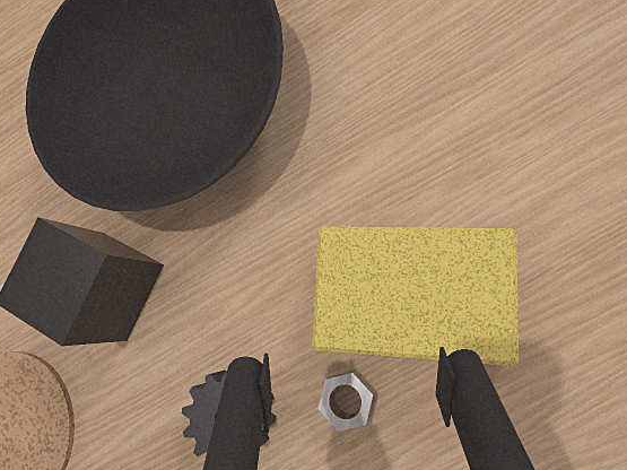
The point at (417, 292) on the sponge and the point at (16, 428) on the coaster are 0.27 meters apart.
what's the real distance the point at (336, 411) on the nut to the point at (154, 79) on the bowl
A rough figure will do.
Approximately 0.24 meters.
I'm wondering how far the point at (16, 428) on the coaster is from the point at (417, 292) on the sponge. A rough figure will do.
0.27 meters.
